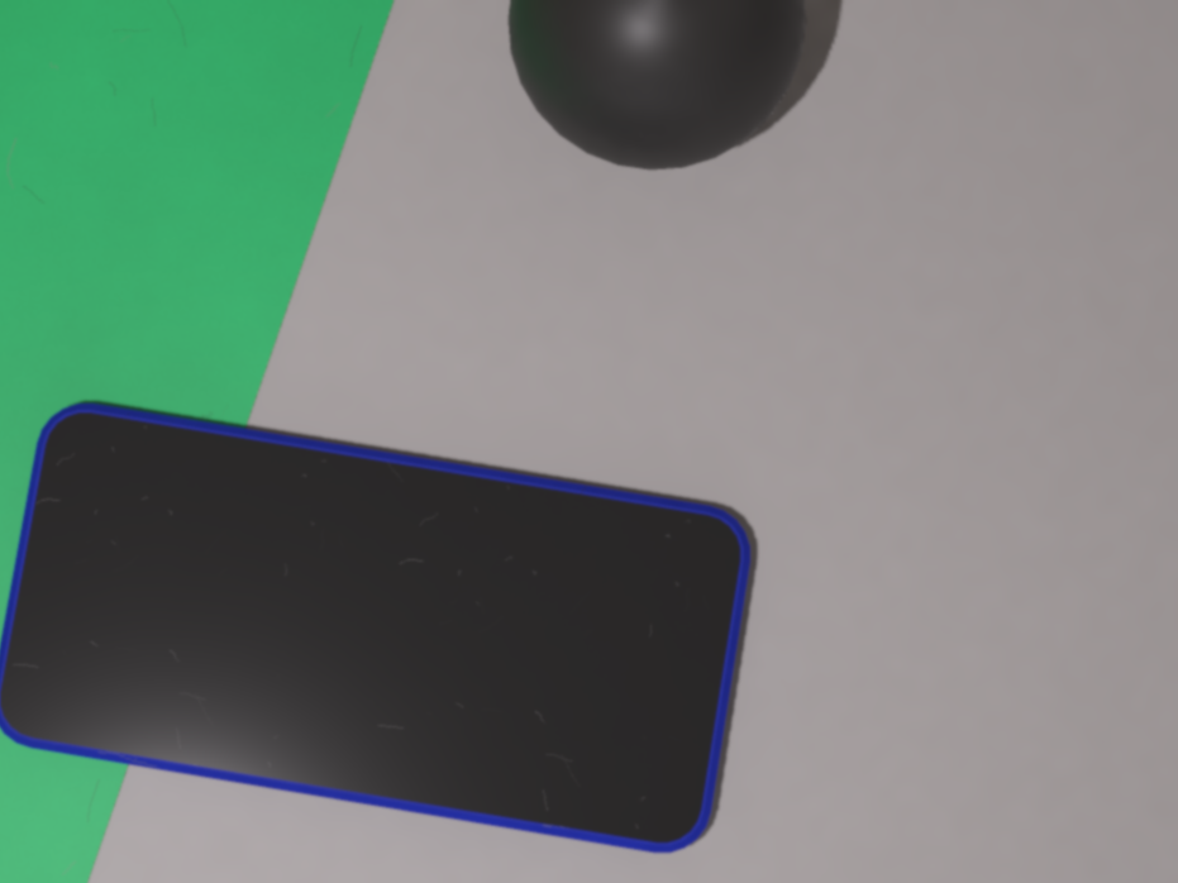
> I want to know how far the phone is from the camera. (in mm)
561
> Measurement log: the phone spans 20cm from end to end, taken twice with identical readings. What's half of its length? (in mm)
100
